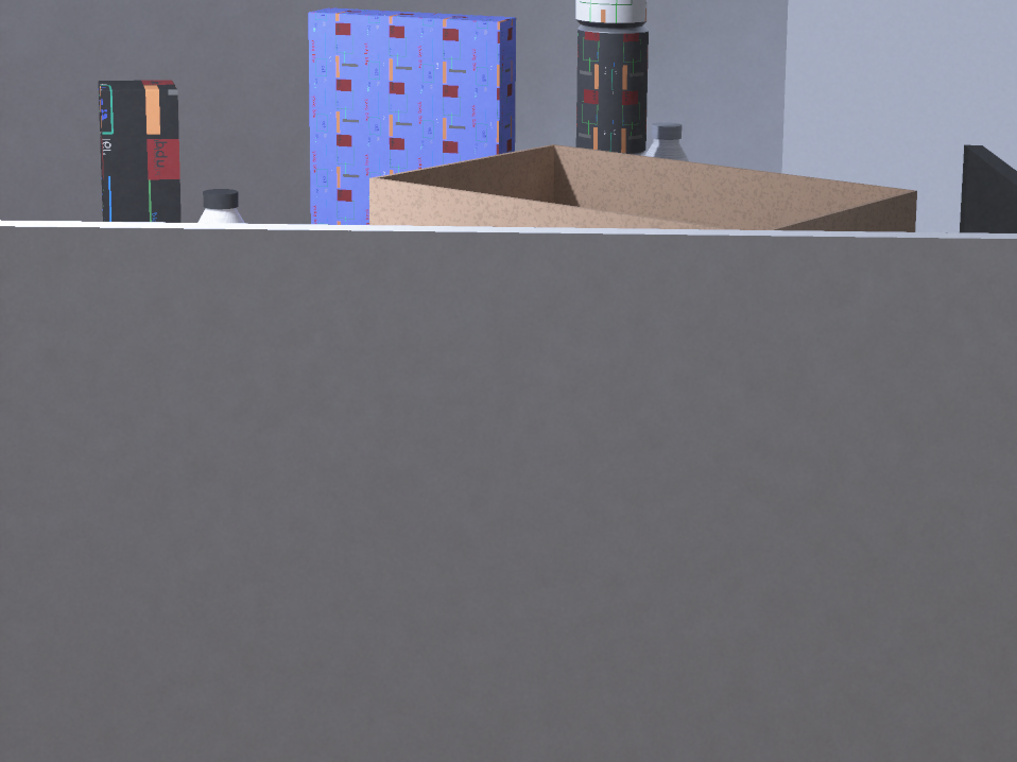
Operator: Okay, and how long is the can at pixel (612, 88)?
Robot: 0.4 ft
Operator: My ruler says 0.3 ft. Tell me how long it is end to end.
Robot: 0.3 ft
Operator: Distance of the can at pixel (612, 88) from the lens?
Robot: 5.6 ft
